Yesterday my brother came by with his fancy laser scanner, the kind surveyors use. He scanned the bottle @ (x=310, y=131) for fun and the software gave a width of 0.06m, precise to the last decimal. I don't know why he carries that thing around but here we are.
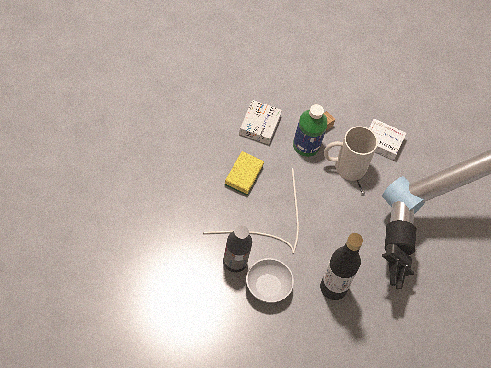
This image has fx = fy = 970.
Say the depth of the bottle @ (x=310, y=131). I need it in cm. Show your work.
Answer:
Real span = 6.0 cm, as given
Edge pixels: (297, 126), (324, 134)
Span in pixels = sqrt((324 - 297)^2 + (134 - 126)^2) = 28 px
Distance = focal length * real span / span in pixels = 970 * 6.0 / 28 = 207.9 cm
